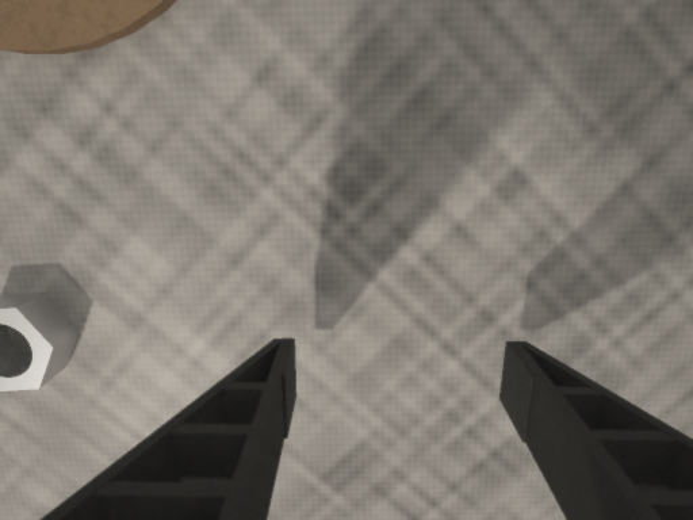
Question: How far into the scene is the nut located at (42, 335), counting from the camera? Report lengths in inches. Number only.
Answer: 3.8

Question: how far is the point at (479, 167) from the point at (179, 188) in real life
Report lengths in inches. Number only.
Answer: 2.6

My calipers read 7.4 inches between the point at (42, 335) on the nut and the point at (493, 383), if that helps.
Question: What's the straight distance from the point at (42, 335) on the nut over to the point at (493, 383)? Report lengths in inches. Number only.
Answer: 7.4

